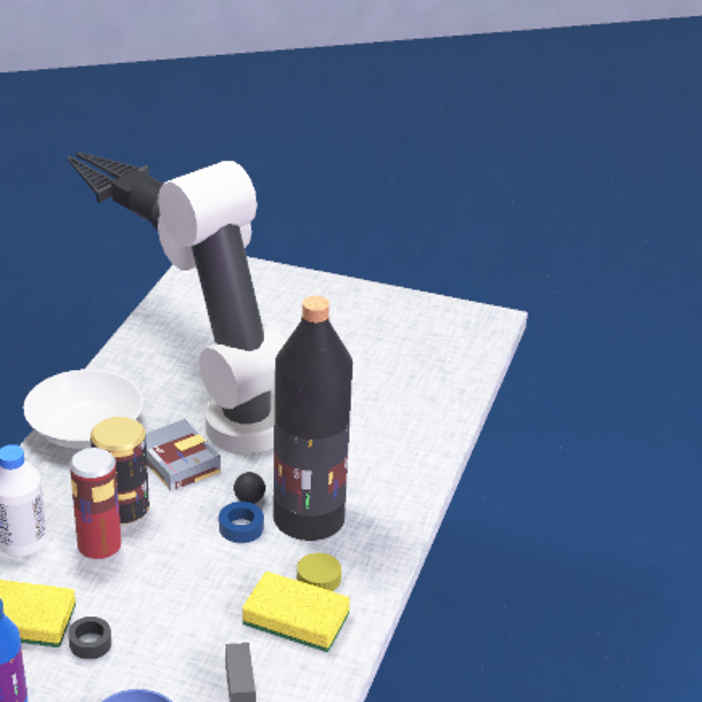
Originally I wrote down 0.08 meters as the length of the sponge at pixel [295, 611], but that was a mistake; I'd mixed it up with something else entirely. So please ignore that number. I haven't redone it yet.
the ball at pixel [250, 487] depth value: 1.72 meters
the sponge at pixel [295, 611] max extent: 0.11 meters
